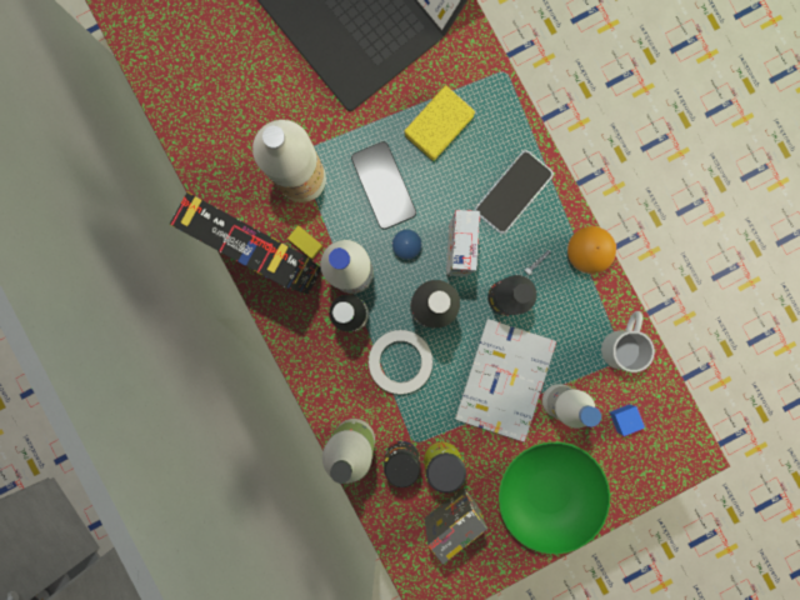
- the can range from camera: 49.3 inches
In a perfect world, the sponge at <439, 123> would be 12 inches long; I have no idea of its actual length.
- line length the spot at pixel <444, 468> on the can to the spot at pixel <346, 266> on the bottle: 15.2 inches
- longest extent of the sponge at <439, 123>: 4.5 inches
